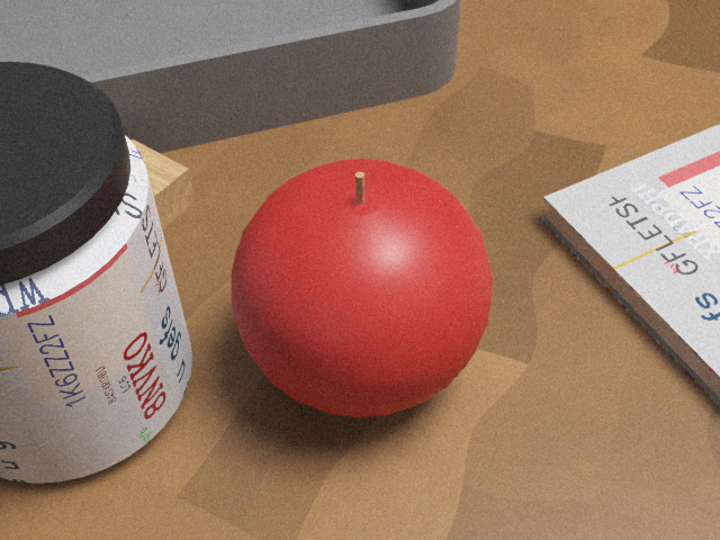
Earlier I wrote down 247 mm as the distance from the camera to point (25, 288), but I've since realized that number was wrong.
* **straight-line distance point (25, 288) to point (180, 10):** 272 mm
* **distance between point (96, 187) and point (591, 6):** 321 mm
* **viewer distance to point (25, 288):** 218 mm
